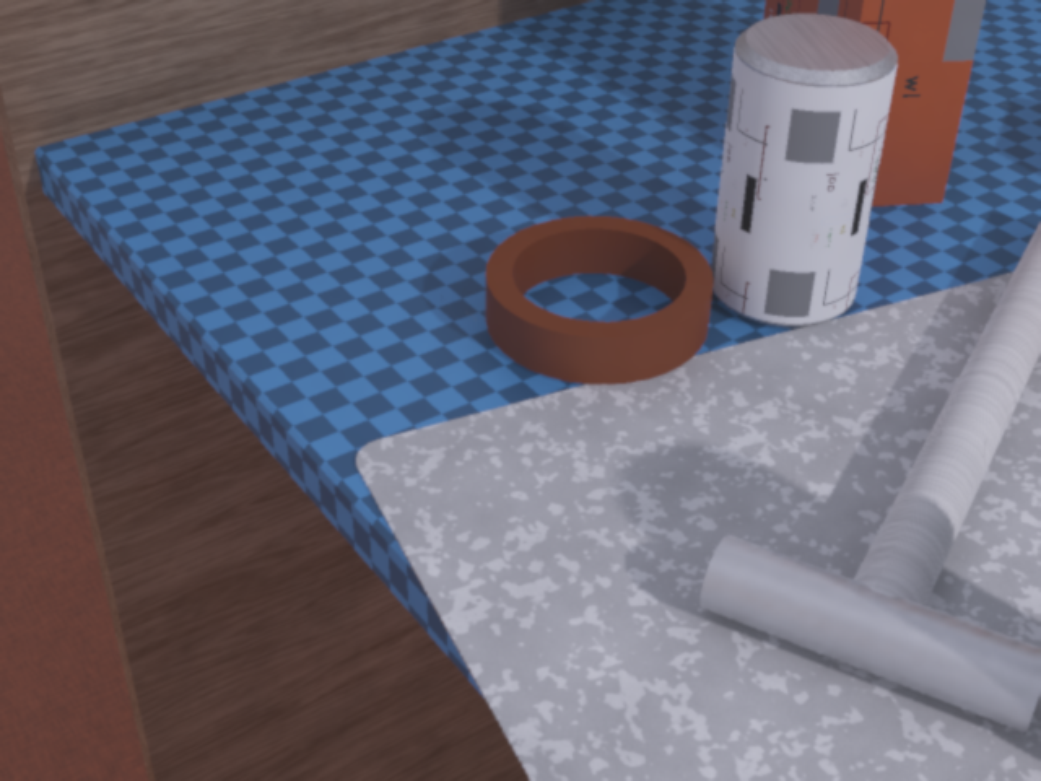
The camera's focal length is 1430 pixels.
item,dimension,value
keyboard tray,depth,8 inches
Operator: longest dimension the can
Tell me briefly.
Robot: Roughly 5.2 inches.
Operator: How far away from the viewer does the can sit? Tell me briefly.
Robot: It's 23 inches away.
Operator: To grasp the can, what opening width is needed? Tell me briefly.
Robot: About 2.5 inches.
